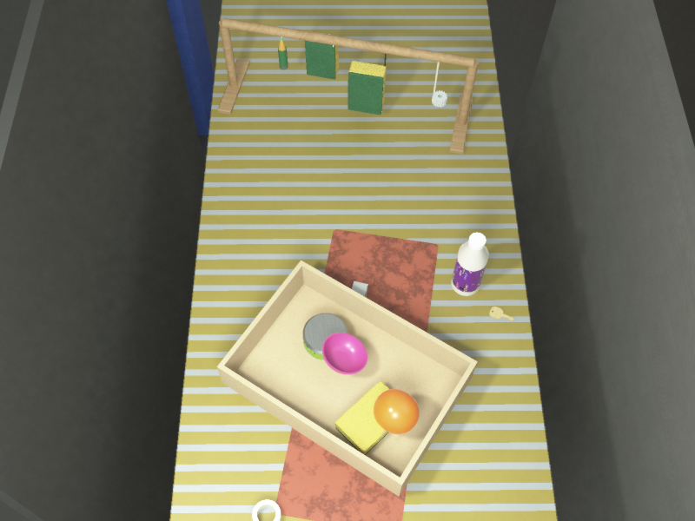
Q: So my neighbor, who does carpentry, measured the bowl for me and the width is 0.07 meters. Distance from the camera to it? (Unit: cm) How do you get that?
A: True span = 7.0 cm, as given
Opposite edges: (327, 337), (361, 370)
Apparent span = sqrt((361 - 327)^2 + (370 - 337)^2) = 47 px
Focal length ≈ 810 px
Distance = focal length * true span / apparent span = 810 * 7.0 / 47 = 120.6 cm
